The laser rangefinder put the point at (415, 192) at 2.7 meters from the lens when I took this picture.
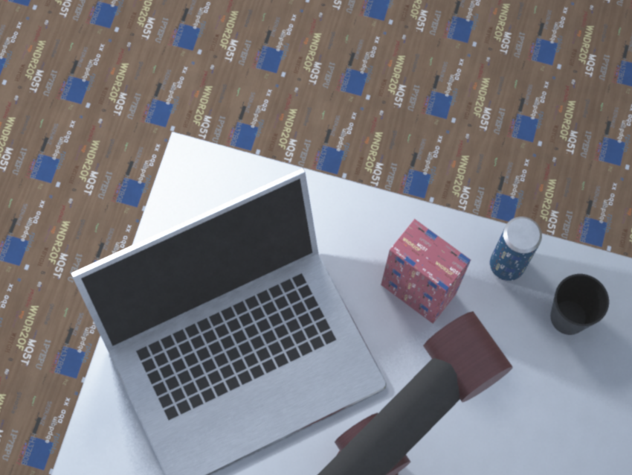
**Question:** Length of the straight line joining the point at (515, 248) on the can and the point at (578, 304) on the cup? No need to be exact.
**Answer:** About 0.2 meters.

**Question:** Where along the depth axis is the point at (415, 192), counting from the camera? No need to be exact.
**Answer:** 2.7 meters.

